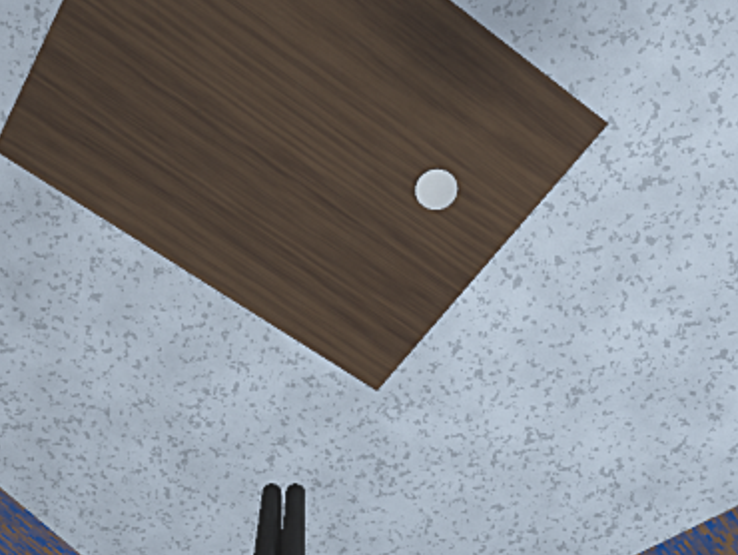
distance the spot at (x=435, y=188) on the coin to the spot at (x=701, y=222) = 0.16 meters
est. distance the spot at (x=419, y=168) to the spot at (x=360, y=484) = 0.24 meters
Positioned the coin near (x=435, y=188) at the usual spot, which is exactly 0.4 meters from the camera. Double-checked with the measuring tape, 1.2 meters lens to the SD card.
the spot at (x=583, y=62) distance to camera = 0.38 meters
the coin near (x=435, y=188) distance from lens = 0.4 meters
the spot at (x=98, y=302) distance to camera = 0.43 meters
